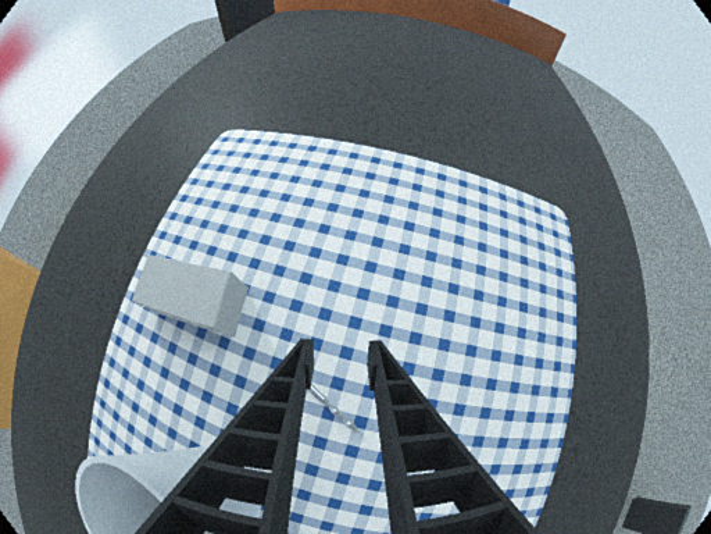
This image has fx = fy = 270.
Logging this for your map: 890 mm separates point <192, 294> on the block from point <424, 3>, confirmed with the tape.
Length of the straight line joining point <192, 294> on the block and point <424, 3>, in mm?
890 mm.
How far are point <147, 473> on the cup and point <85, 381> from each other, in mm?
236 mm.
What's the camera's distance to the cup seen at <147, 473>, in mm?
61 mm.
